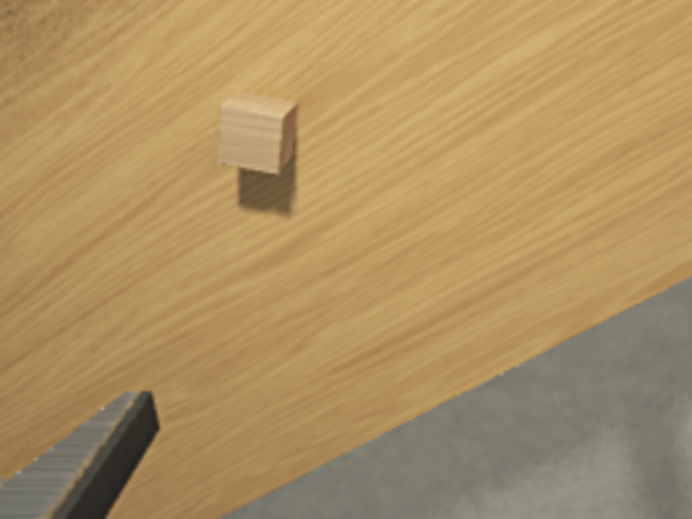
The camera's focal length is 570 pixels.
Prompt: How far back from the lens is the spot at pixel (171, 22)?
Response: 412 millimetres

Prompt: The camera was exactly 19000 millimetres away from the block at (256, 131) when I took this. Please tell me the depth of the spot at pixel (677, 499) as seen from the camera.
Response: 1717 millimetres

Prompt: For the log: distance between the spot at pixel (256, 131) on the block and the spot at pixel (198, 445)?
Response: 342 millimetres

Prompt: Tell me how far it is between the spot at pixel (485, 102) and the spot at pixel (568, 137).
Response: 68 millimetres

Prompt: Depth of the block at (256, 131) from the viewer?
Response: I think there's been a mix-up: it looks like 396 millimetres, not 19000 millimetres.

